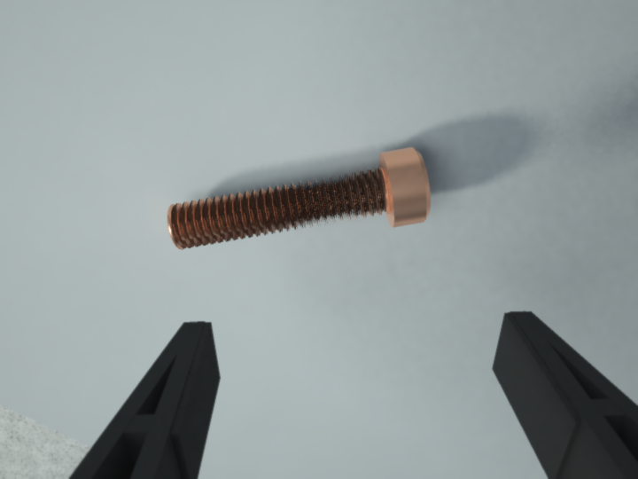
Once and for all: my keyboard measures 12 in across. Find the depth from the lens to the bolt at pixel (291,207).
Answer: roughly 5.6 in
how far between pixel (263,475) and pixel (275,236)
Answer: roughly 5.6 in
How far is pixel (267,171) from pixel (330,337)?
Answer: roughly 3.1 in
